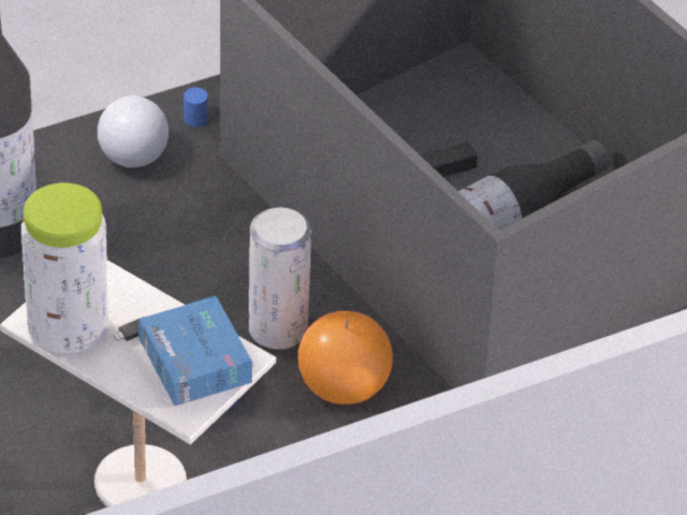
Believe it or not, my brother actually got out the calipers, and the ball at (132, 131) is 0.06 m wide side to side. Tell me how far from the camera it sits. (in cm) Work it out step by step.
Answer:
Actual size ~ 6.0 cm (from the question)
Opposite edges: (98, 131), (167, 131)
Size in pixels = 167 - 98 = 69 px
Focal length ~ 3250 px
Distance from the camera = focal length * actual size / size in pixels = 3250 * 6.0 / 69 = 282.6 cm
